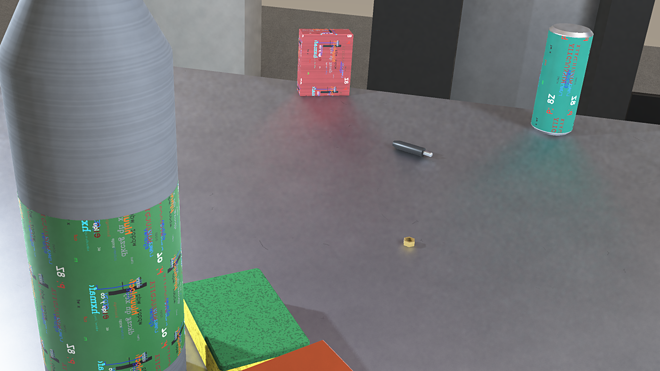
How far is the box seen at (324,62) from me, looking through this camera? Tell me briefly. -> Close to 39.3 inches.
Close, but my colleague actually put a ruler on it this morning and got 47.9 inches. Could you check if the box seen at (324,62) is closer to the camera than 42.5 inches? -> no
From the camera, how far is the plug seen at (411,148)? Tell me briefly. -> Depth: 41 inches.
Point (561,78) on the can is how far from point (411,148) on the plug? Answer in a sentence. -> I get 10.3 inches.
